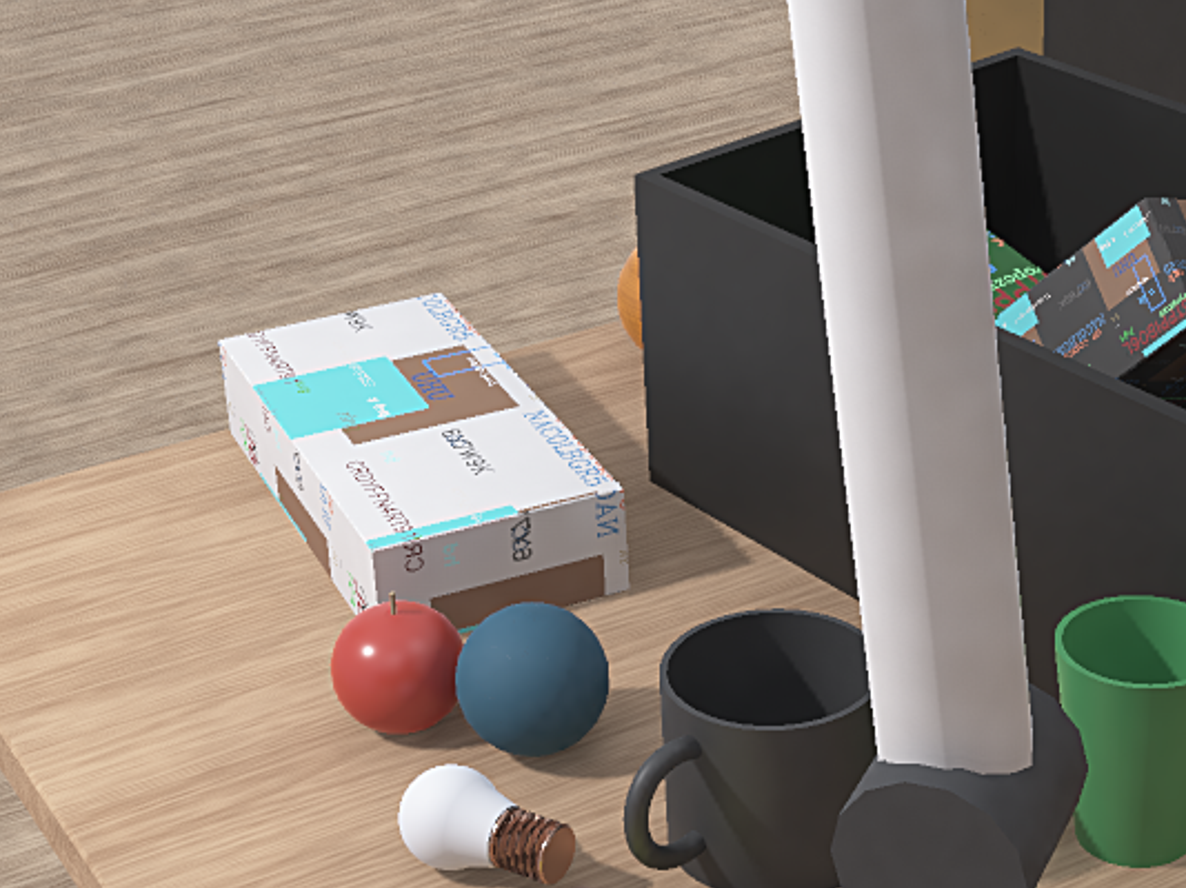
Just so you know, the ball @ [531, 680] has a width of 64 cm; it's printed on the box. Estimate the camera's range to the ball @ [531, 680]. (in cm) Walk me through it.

64 cm can't be right, so I'll go by the picture.
Physical size ≈ 6.4 cm
Opposite edges: (478, 733), (585, 626)
Apparent size = √((585 - 478)² + (733 - 626)²) = 151 px
Focal length ≈ 2800 px
Distance = focal length × physical size / apparent size = 2800 × 6.4 / 151 = 118.7 cm
